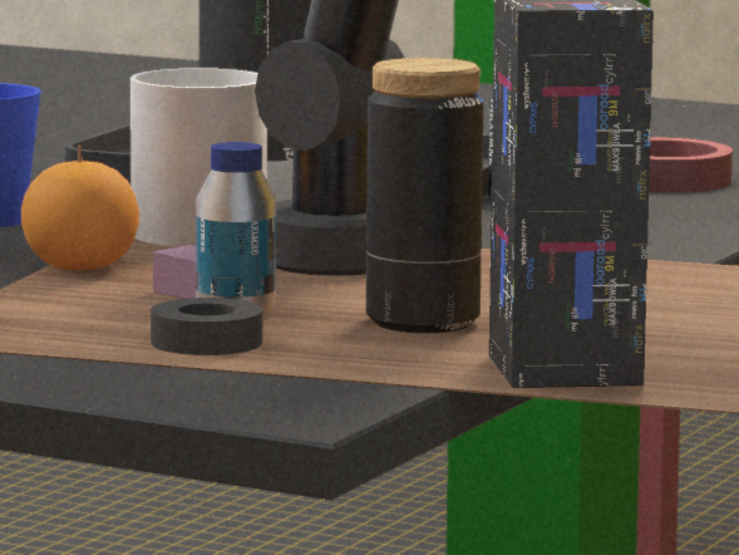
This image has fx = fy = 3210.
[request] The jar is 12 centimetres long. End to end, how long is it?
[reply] 12 centimetres.
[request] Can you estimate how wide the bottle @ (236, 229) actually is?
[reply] 4 centimetres.
